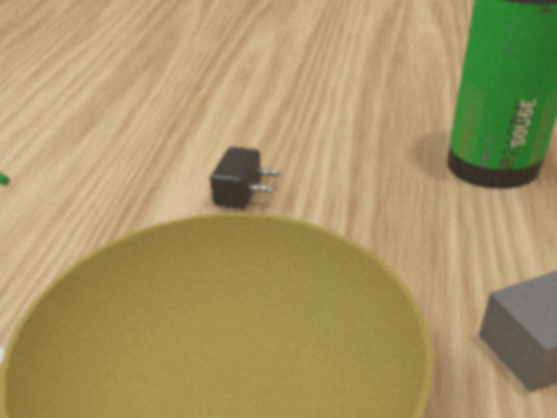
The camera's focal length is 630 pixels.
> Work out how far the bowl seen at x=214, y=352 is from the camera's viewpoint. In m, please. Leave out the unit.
0.308
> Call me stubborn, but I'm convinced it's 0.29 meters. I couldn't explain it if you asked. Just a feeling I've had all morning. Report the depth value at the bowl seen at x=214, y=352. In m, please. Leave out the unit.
0.308
